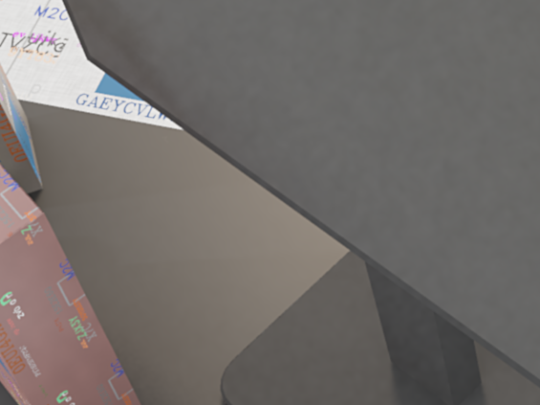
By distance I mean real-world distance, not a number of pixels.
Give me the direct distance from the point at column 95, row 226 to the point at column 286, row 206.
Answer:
13.9 cm
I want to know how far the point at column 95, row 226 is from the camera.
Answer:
120.1 cm
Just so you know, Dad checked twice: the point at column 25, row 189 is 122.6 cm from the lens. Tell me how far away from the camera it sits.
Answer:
122.6 cm
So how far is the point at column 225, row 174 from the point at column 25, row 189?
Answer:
14.8 cm
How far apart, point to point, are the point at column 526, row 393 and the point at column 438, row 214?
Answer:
25 cm
